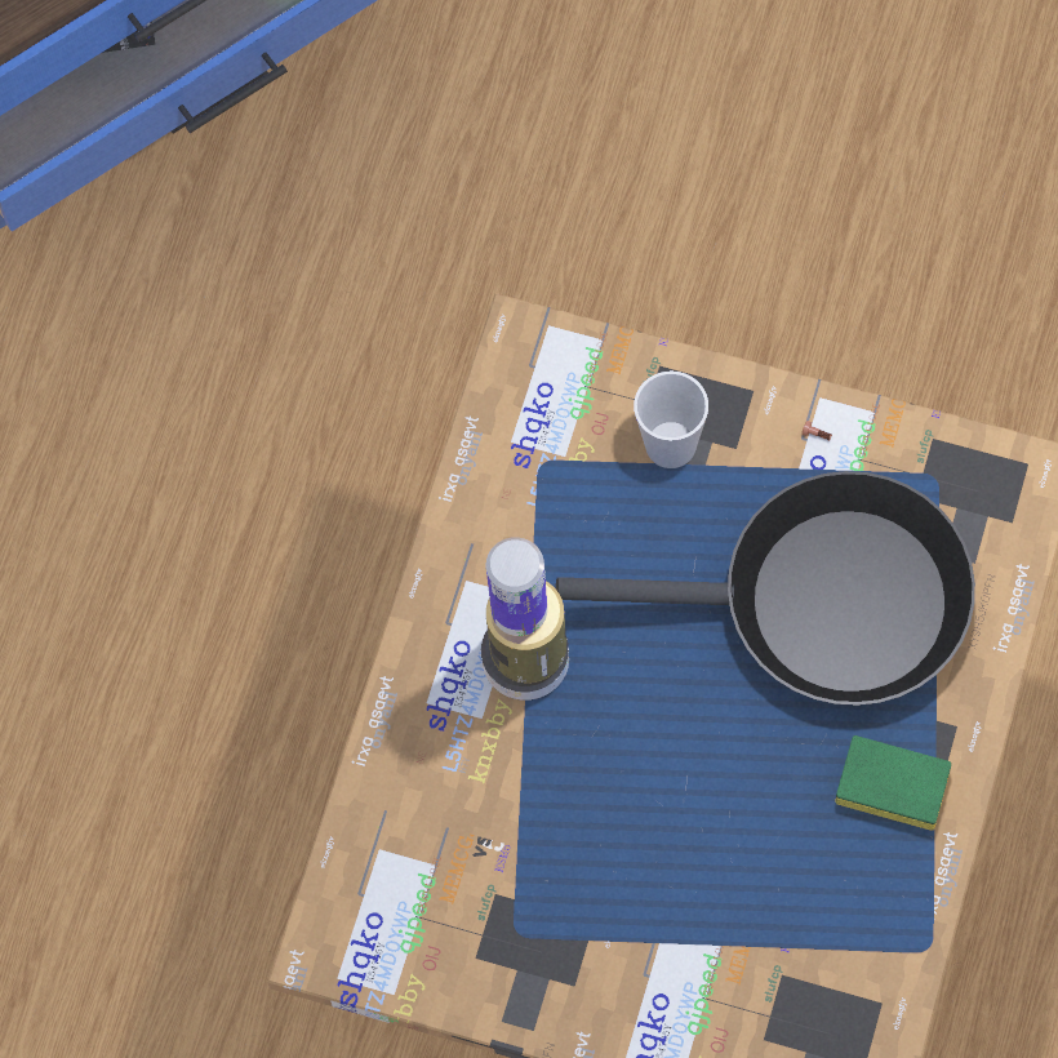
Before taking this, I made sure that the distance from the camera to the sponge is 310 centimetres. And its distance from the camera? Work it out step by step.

Depth ≈ 310.0 cm (your figure)
So the depth is 310.0 cm.
